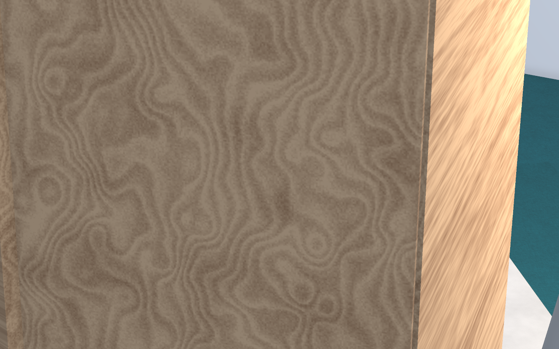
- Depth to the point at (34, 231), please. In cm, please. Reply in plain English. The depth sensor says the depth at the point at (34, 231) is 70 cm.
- The answer is 70 cm.
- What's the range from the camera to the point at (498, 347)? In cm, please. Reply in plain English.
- 99.1 cm from the camera.
